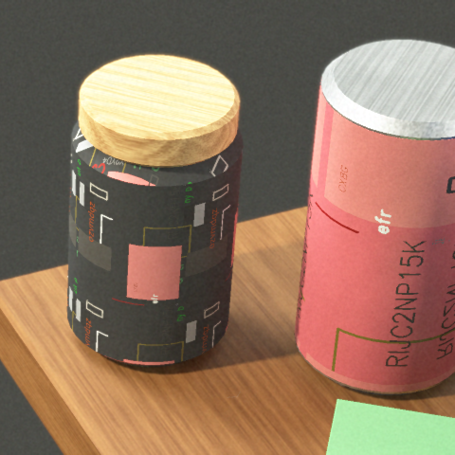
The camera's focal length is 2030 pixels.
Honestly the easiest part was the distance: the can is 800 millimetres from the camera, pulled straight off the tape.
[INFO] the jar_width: 69 millimetres.
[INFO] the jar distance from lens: 812 millimetres.
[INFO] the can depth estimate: 800 millimetres.
